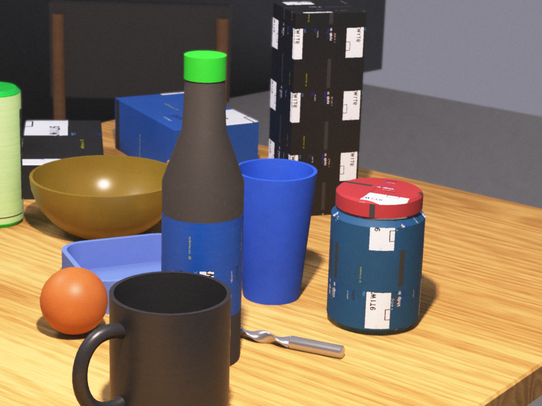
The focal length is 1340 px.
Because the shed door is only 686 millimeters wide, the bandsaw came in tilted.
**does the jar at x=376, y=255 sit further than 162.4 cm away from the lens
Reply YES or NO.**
NO

